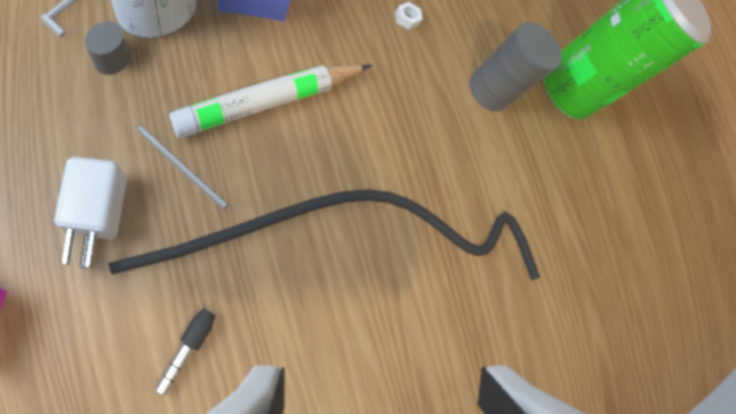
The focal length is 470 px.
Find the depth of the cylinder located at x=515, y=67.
That's 26.9cm.

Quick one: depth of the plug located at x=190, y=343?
21.3cm from the camera.

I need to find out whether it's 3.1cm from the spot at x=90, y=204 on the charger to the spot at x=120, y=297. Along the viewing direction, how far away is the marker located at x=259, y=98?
Its depth is about 25.3cm.

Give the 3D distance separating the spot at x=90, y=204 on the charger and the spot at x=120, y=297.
The distance is about 5.3cm.

